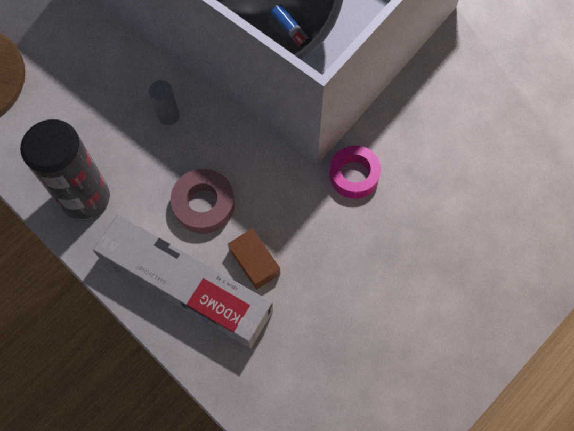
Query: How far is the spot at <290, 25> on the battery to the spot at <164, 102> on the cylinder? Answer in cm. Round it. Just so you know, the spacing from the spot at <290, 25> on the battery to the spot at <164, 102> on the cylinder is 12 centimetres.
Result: 12 centimetres
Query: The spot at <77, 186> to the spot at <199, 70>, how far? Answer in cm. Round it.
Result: 15 centimetres
